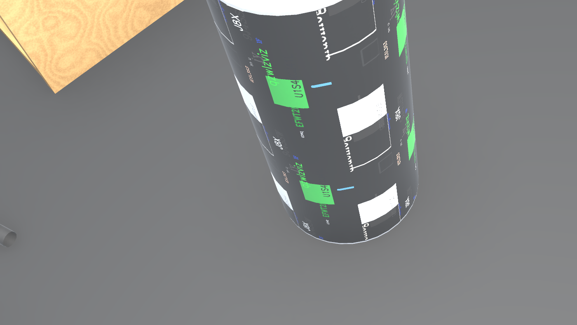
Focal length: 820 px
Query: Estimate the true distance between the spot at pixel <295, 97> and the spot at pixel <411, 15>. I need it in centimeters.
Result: 15 centimetres
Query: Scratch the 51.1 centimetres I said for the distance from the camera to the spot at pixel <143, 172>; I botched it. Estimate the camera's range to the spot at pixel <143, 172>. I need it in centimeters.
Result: 33.7 centimetres
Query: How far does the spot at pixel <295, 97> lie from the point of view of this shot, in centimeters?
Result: 22.3 centimetres
